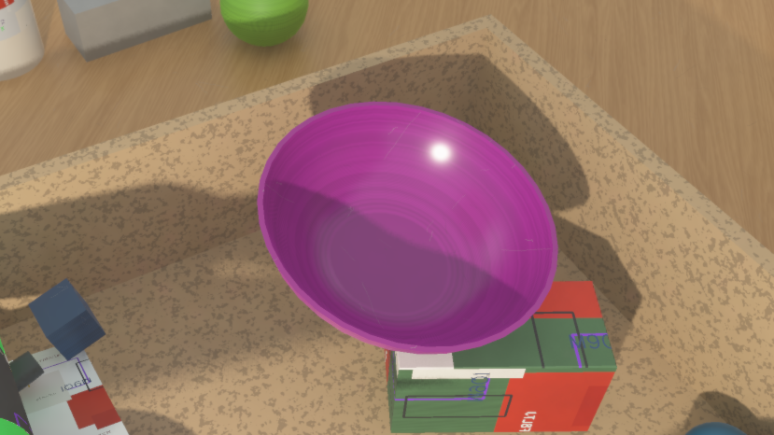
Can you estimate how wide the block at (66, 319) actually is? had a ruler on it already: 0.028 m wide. 0.028 m
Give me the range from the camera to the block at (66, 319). around 0.478 m
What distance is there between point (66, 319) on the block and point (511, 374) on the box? around 0.251 m
